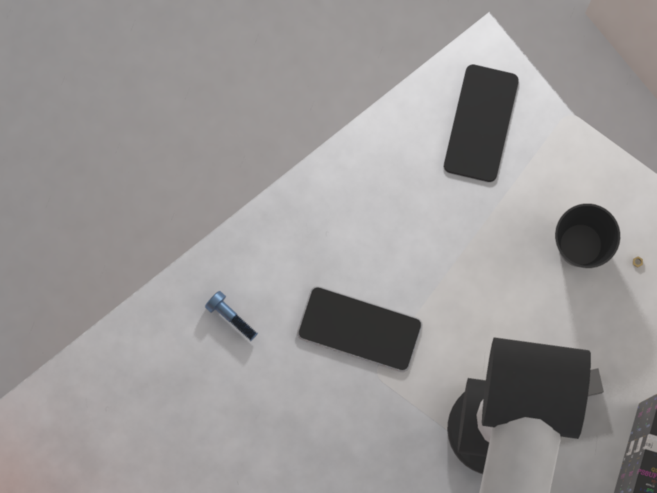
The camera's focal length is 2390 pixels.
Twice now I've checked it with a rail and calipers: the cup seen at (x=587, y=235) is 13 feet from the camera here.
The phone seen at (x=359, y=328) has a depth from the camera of 12.9 feet.
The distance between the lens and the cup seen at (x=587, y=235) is 13 feet.
